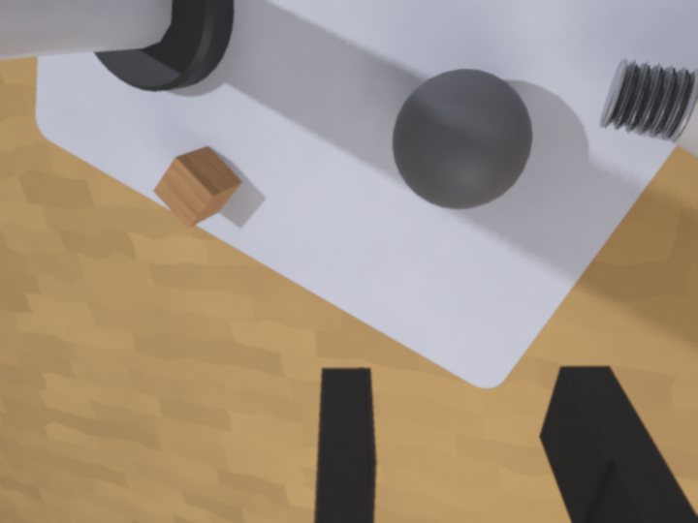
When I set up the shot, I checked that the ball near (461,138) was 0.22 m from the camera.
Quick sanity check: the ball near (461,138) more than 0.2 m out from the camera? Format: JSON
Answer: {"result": true}
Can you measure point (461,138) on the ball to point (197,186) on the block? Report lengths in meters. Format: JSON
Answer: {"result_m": 0.17}
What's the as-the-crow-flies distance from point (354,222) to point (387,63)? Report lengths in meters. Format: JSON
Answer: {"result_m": 0.1}
